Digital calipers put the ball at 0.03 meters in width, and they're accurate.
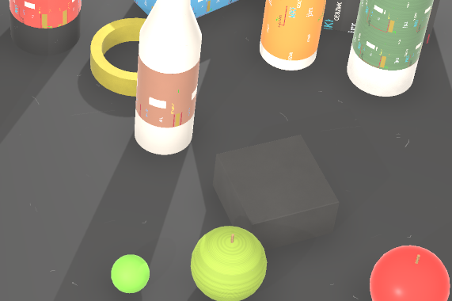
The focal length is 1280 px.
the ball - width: 0.03 meters
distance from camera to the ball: 1.028 meters
